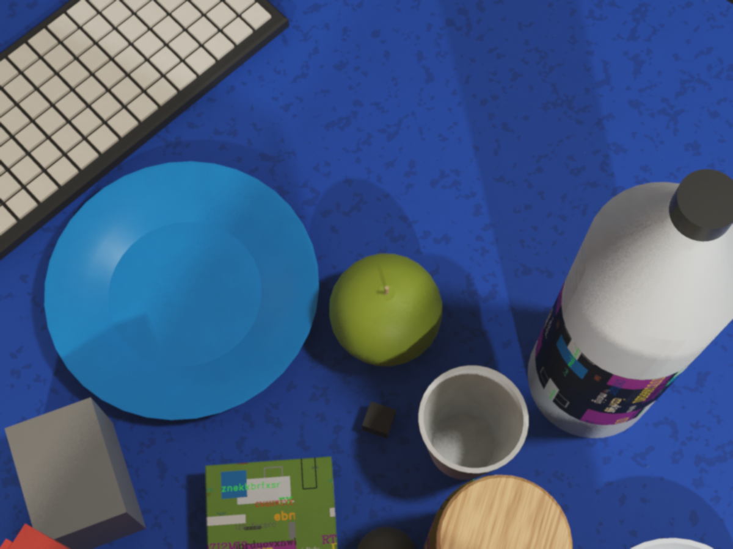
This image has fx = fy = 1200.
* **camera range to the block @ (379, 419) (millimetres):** 818
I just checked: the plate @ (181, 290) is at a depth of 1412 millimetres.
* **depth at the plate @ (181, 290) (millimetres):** 1412
